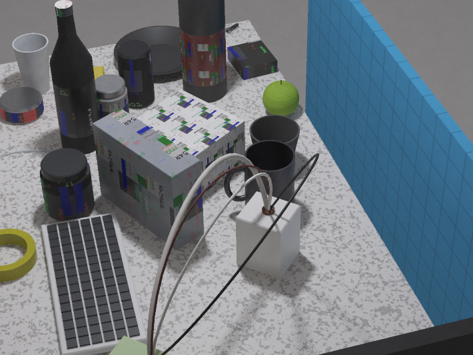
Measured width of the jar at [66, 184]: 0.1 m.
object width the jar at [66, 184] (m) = 0.1
